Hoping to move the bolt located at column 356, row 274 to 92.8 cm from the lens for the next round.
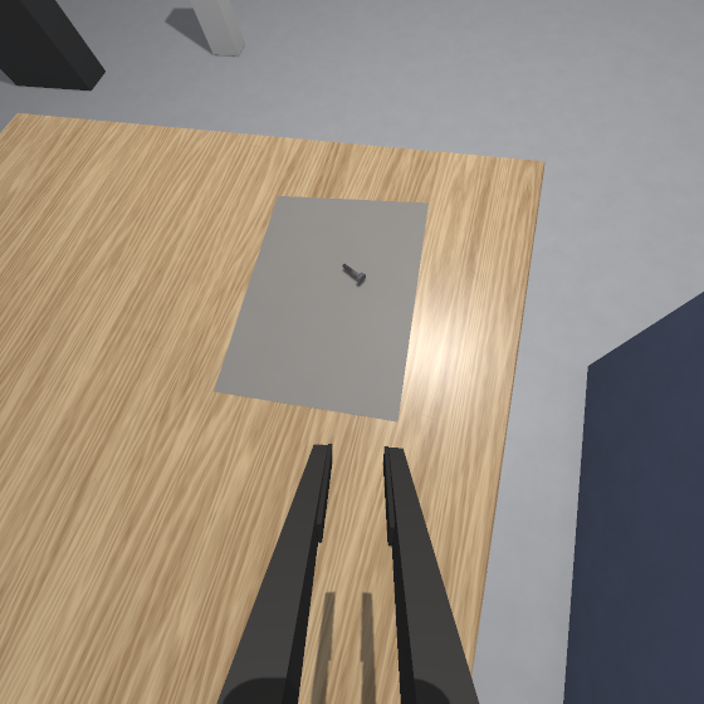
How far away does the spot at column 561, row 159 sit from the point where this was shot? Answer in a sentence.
The camera depth at the spot at column 561, row 159 is 118.1 cm.
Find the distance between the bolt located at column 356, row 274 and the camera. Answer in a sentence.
Relative to the camera, the bolt located at column 356, row 274 sits at a depth of 39.9 cm.
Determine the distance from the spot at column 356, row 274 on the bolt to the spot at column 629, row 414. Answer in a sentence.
Taking depth into account, the spot at column 356, row 274 on the bolt and the spot at column 629, row 414 are 66 cm apart.
